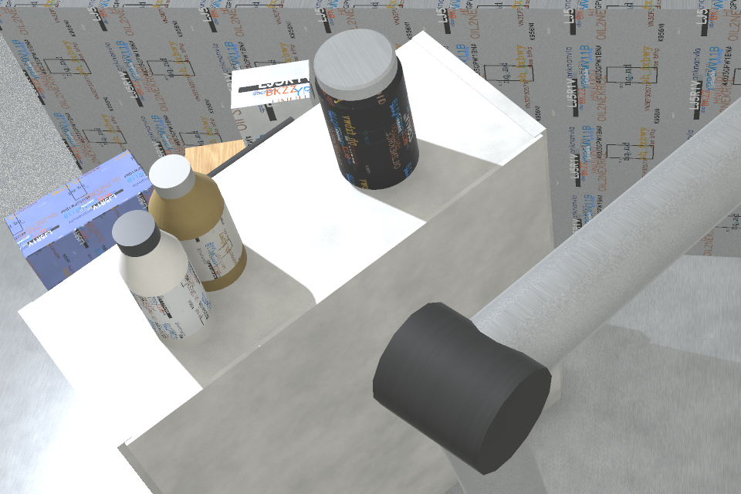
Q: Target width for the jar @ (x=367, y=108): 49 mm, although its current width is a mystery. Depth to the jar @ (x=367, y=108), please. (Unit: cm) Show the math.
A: Actual size ≈ 6.3 cm
Endpoints: (325, 119), (407, 99)
Apparent size = √((407 − 325)² + (119 − 99)²) = 84 px
Focal length ≈ 1210 px
Depth = focal length × actual size ÷ apparent size = 1210 × 6.3 ÷ 84 = 90.8 cm
